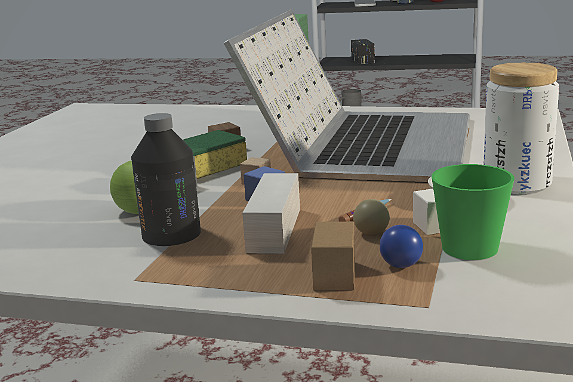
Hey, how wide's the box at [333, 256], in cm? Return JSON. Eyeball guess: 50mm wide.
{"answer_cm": 4}
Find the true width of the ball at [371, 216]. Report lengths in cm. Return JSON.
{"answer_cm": 3.8}
